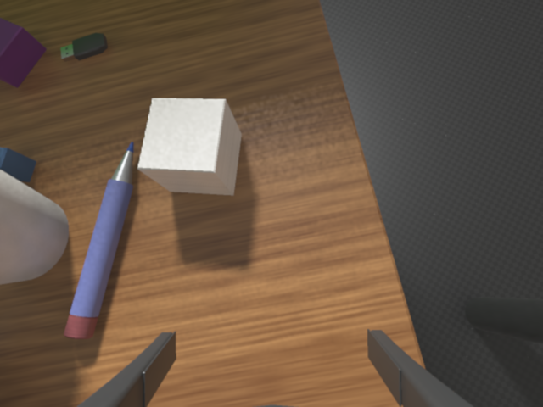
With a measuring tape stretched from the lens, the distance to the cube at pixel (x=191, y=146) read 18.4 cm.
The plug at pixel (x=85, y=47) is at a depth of 26.3 cm.
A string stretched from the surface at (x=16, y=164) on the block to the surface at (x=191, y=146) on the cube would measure 14.3 cm.
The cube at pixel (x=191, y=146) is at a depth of 18.4 cm.
